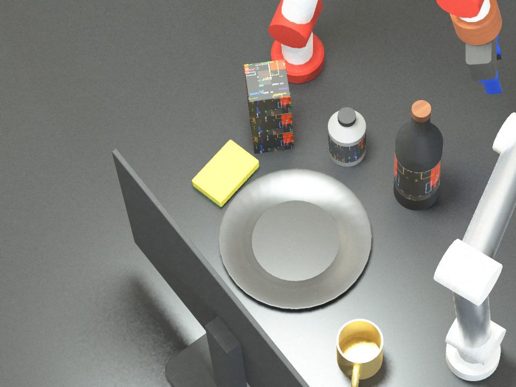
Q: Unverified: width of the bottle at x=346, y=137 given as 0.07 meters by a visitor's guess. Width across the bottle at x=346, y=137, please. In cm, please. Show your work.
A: Distance ≈ 336.5 cm
Opposite edges: (328, 136), (365, 136)
Apparent size = 365 - 328 = 37 px
Focal length ≈ 2050 px
Physical size = distance × apparent size / focal length = 336.5 × 37 / 2050 = 6.1 cm
